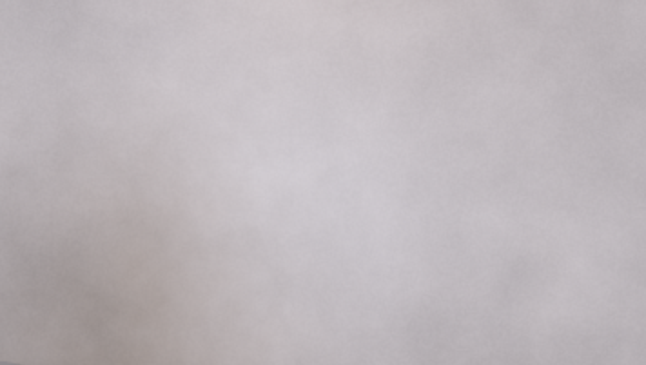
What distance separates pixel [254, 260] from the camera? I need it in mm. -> about 222 millimetres
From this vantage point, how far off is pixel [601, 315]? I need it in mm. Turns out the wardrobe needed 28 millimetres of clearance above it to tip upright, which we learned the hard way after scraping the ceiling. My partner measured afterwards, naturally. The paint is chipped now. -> about 233 millimetres
